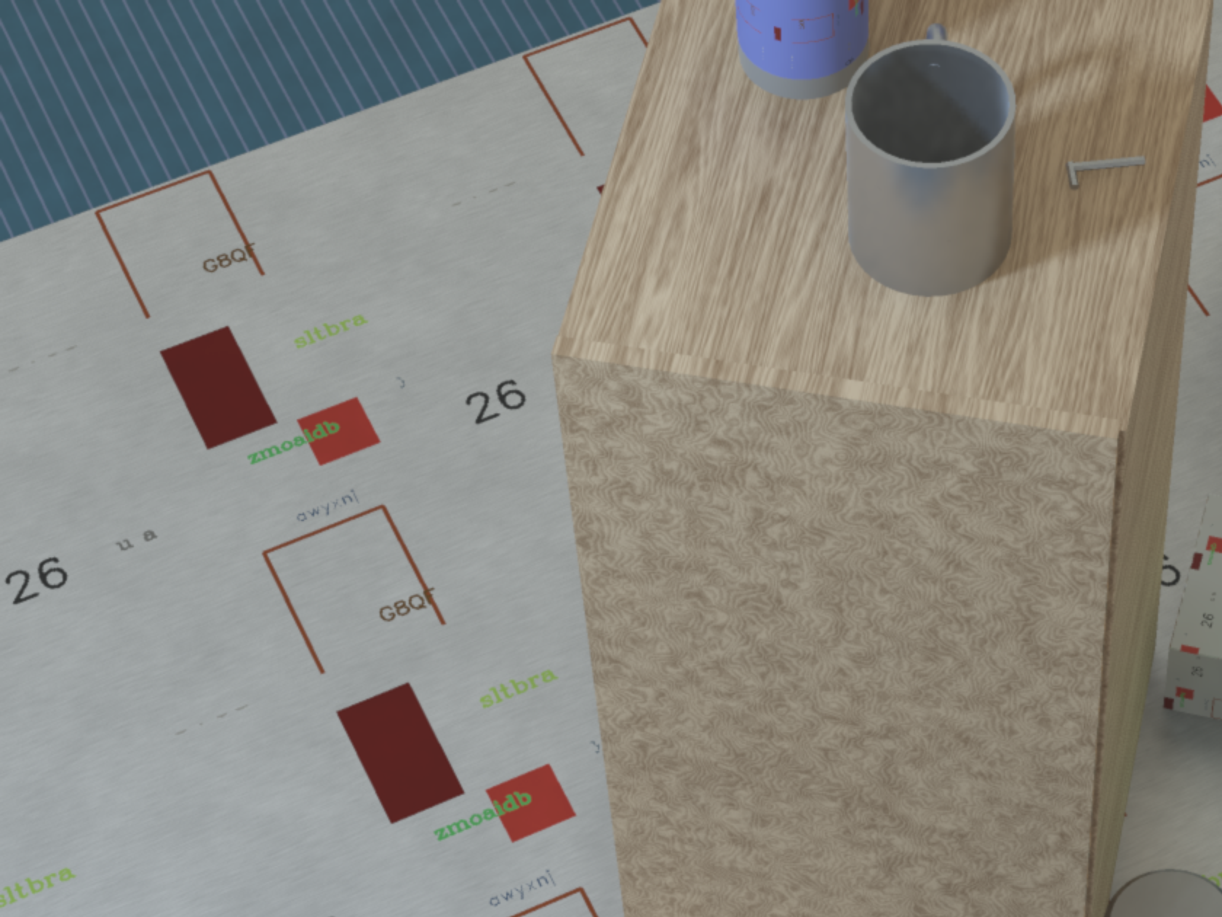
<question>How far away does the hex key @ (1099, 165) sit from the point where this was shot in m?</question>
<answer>1.88</answer>
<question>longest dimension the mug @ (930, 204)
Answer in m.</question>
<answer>0.13</answer>
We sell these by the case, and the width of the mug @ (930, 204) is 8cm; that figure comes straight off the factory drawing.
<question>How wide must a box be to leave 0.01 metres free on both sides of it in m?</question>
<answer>0.1</answer>
